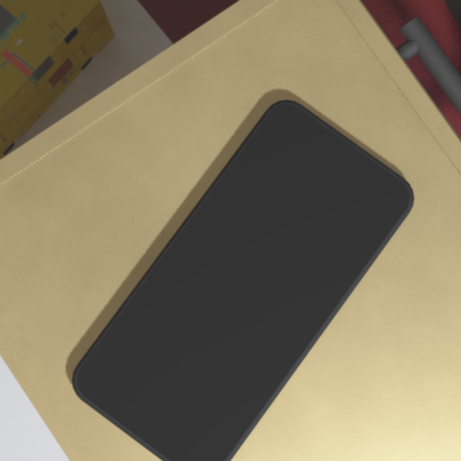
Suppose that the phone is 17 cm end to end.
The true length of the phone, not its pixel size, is 17 cm.
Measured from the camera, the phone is 49 cm away.
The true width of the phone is 8 cm.
